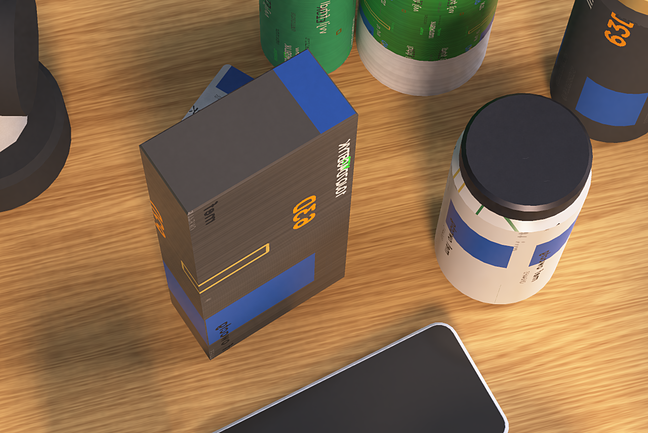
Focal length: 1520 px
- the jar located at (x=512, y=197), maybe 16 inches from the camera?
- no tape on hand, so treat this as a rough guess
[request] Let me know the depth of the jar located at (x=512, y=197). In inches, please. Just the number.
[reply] 27.6
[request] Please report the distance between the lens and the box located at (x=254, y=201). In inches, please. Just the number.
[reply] 25.7
